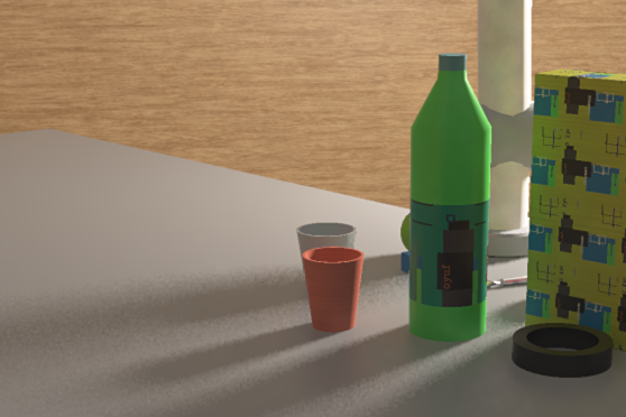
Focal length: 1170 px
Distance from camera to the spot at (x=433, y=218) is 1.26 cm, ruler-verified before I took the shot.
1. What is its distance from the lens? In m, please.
That 1.26 cm doesn't fit this picture. I'd estimate 1.26 m.
